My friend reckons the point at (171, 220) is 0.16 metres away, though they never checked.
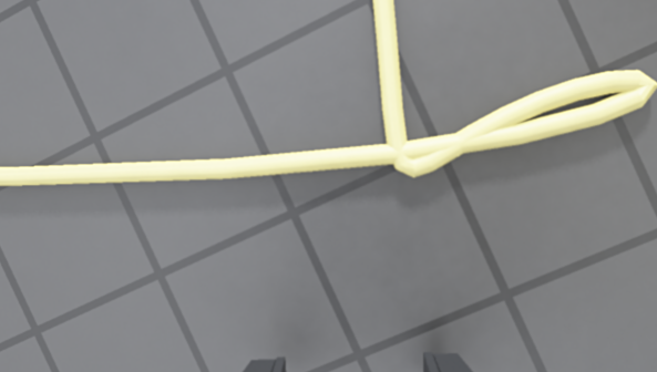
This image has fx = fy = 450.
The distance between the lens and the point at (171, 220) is 0.13 metres.
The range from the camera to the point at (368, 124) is 0.12 metres.
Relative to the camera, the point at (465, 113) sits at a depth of 0.11 metres.
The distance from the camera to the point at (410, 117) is 0.12 metres.
